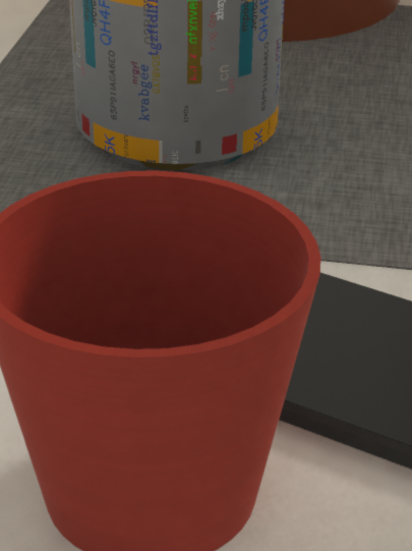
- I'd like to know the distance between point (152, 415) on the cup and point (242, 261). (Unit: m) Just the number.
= 0.07
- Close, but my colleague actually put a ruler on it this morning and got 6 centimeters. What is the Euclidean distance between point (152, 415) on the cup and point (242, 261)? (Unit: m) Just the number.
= 0.06
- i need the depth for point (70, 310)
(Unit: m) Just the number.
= 0.282
